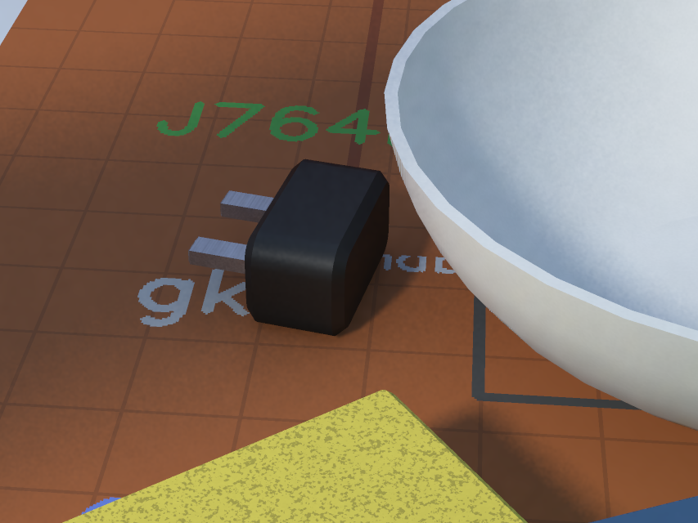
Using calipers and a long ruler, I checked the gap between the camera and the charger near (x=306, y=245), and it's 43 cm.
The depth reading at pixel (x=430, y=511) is 33 cm.
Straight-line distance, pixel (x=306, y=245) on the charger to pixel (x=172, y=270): 6 cm.
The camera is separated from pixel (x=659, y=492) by 39 cm.
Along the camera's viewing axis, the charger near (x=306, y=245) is 43 cm out.
